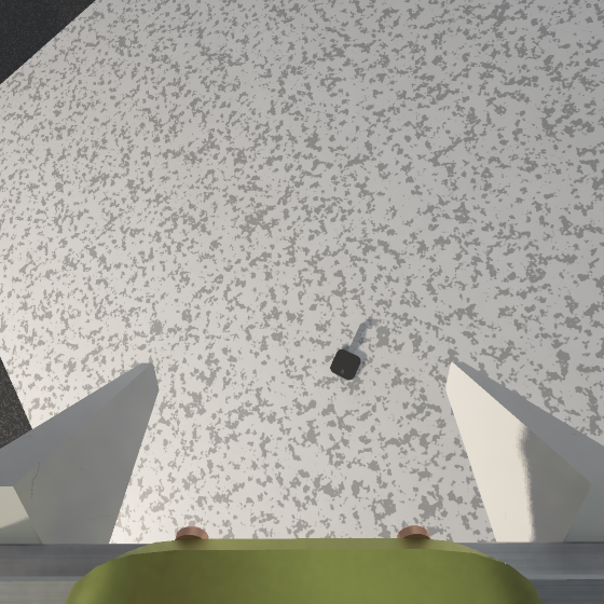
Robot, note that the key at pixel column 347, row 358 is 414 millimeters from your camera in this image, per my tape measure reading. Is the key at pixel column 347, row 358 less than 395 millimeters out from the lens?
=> no
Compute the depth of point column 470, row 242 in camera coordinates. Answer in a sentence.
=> Point column 470, row 242 has a depth from the camera of 413 millimeters.
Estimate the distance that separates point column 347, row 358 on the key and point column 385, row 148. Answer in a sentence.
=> The distance from point column 347, row 358 on the key to point column 385, row 148 is 257 millimeters.
